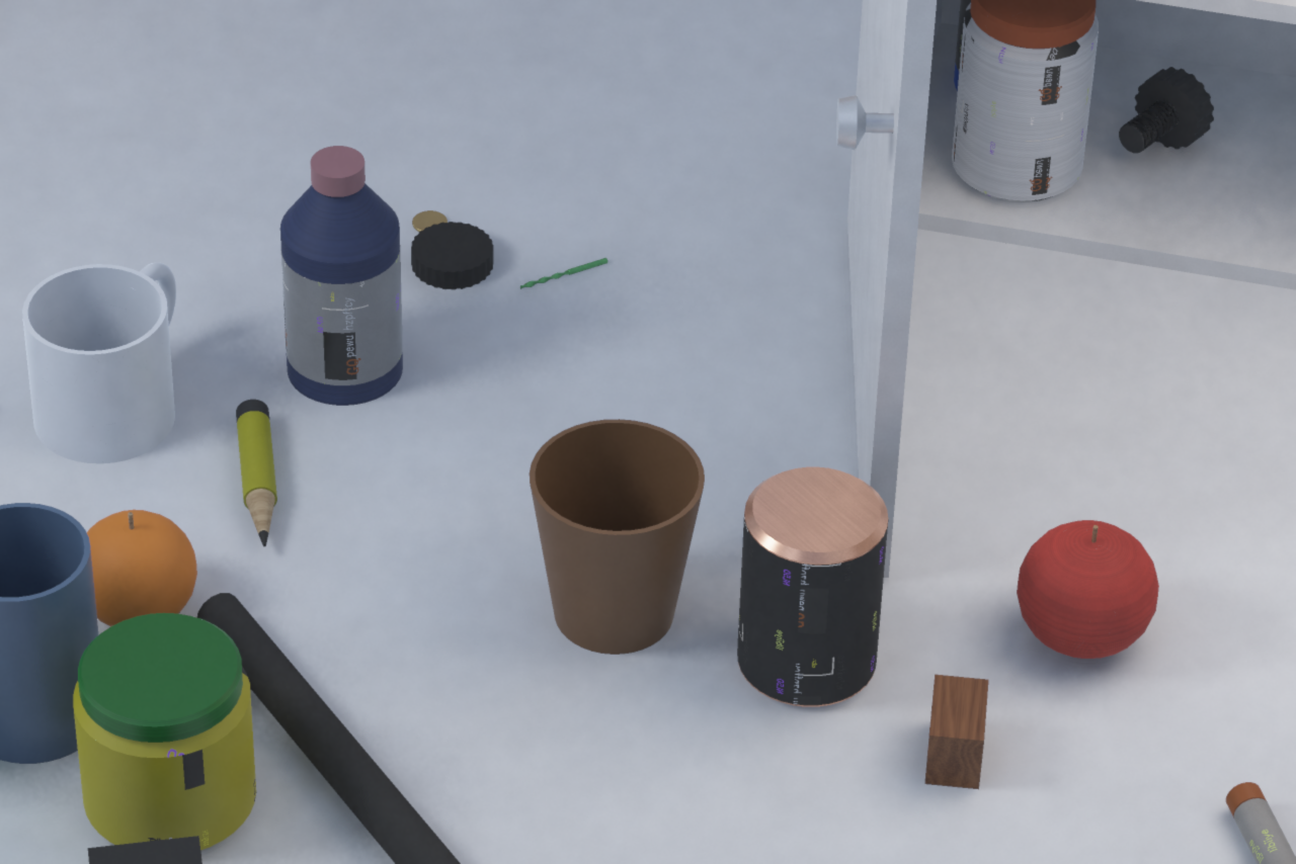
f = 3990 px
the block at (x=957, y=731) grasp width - 0.03 metres
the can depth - 2.03 metres
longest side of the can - 0.13 metres
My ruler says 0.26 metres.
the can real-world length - 0.26 metres
